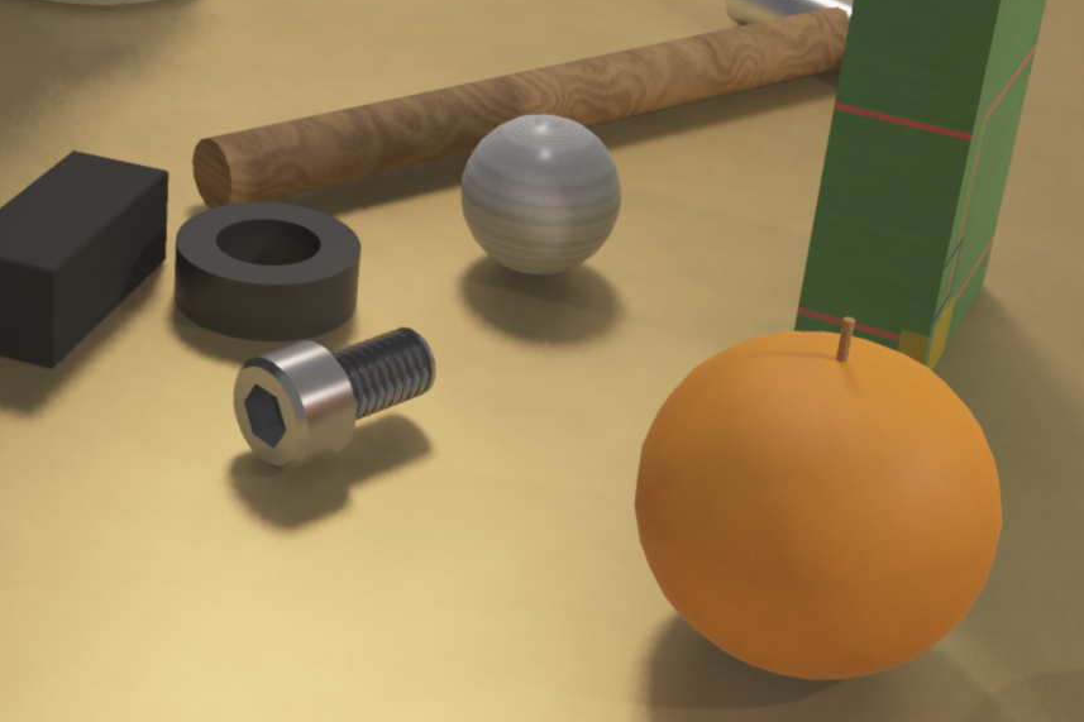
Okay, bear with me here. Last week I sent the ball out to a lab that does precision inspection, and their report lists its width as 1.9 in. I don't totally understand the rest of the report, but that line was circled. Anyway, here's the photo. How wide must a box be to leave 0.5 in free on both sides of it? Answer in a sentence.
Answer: That would be 2.9 in.
